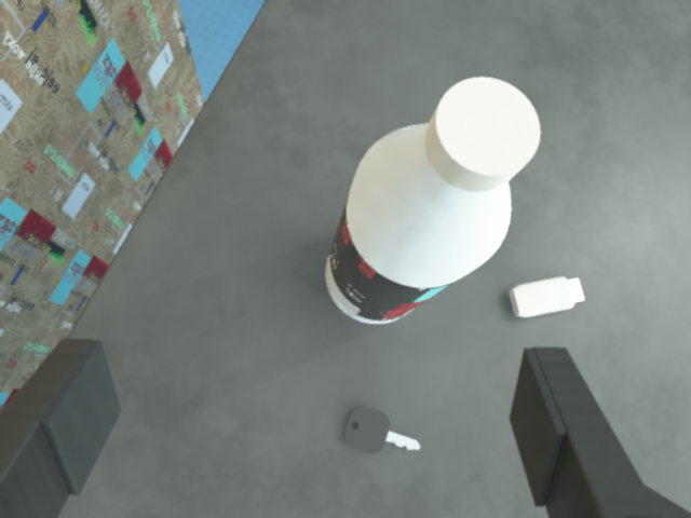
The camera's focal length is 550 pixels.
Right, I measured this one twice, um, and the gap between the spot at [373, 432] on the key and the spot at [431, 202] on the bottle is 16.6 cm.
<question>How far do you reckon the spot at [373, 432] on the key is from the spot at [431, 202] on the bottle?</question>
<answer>16.6 cm.</answer>
